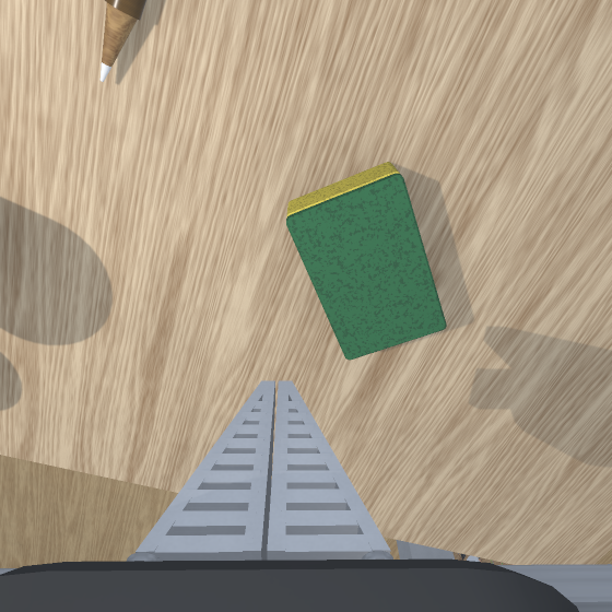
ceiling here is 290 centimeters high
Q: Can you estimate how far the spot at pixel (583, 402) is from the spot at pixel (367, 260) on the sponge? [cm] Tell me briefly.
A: Close to 20.4 centimetres.
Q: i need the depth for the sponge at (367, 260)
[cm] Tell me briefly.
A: Approximately 22 centimetres.
